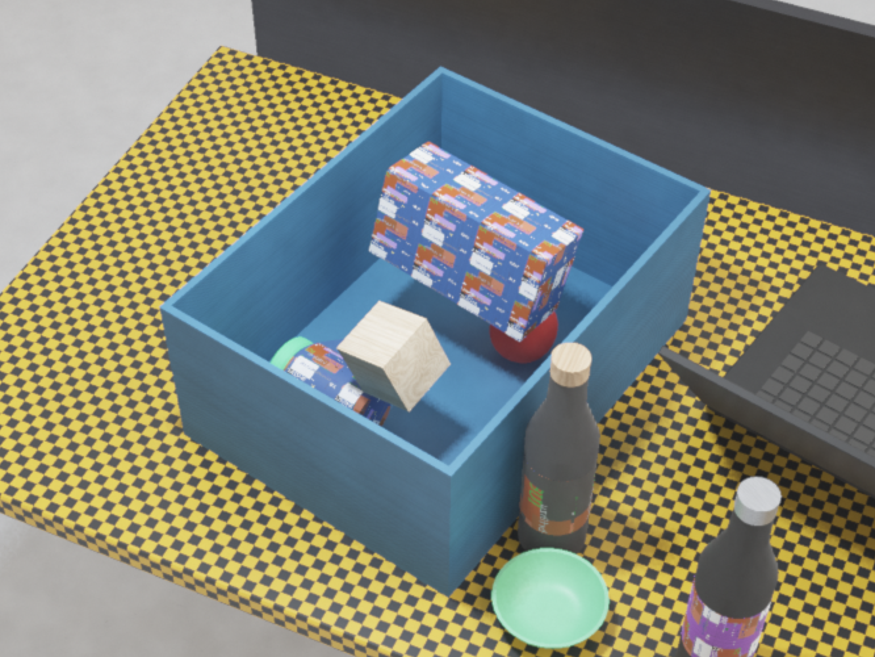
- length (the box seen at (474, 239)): 7.2 in
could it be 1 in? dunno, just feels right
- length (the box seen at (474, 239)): 7.2 in
